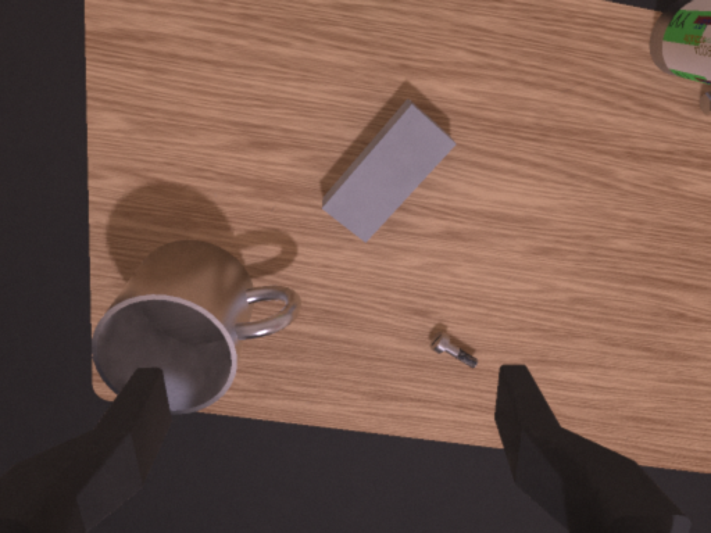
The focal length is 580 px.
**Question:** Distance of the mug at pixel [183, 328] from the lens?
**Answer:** approximately 40.5 cm

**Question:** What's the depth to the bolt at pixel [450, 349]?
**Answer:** approximately 41 cm

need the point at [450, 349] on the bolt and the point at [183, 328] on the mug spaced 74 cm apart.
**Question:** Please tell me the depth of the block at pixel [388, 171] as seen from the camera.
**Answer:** approximately 34.4 cm

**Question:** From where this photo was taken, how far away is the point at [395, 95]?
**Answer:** approximately 34.5 cm

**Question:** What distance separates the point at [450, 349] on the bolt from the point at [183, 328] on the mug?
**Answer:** approximately 18.8 cm

